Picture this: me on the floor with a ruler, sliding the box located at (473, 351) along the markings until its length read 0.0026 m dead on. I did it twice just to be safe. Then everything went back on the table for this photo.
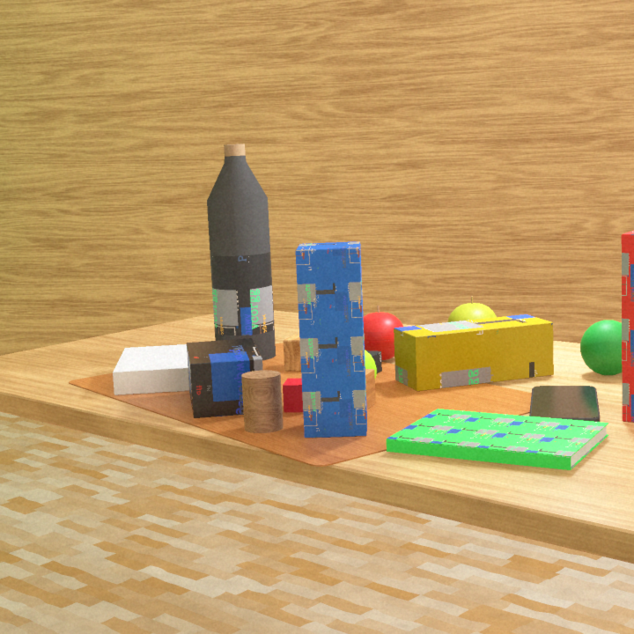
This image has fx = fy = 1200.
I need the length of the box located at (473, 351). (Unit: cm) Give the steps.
0.0026 m can't be right, so I'll go by the picture.
Distance ≈ 155.5 cm
Edges: (394, 360), (552, 344)
Size in the image = √((552 − 394)² + (360 − 344)²) = 159 px
True size = distance × size in the image / focal length = 155.5 × 159 / 1200 = 20.6 cm
